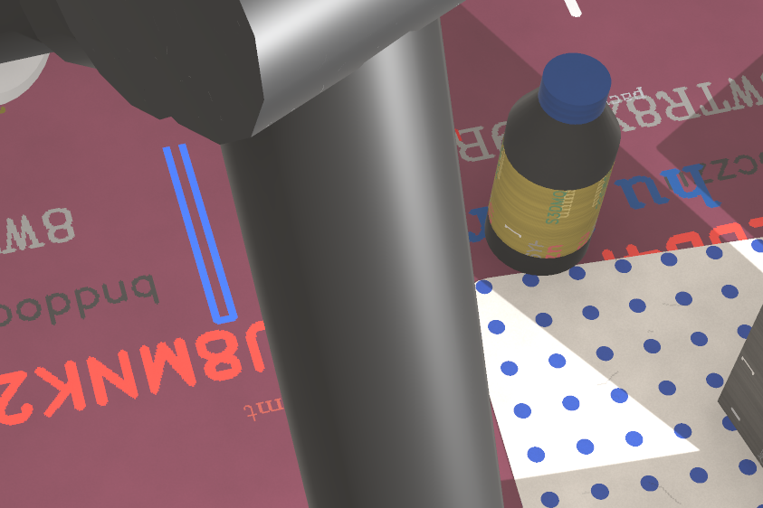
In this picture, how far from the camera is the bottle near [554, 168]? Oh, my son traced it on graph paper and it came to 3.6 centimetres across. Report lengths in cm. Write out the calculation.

True size ≈ 3.6 cm (as stated)
Edges: (500, 151), (609, 176)
Apparent size = √((609 − 500)² + (176 − 151)²) = 112 px
Focal length ≈ 1810 px
Distance = focal length × true size ÷ apparent size = 1810 × 3.6 ÷ 112 = 58.2 cm
